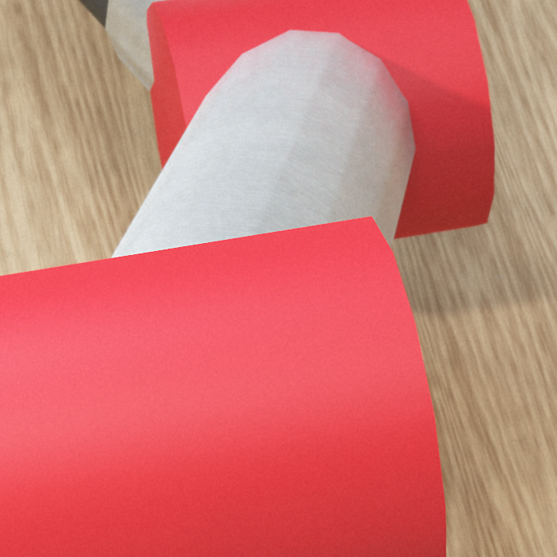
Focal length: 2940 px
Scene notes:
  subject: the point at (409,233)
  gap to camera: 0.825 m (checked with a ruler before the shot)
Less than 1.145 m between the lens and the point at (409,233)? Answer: Yes
